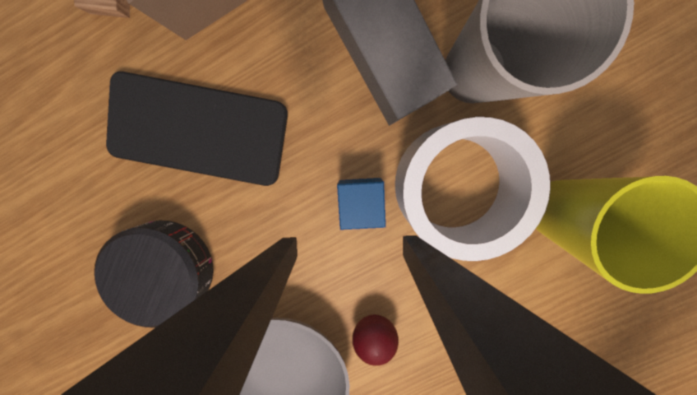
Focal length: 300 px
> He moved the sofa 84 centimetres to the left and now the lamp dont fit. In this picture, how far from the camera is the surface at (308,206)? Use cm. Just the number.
26.5
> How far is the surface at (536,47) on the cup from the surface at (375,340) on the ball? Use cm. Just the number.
24.1
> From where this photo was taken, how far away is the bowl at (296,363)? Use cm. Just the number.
28.4
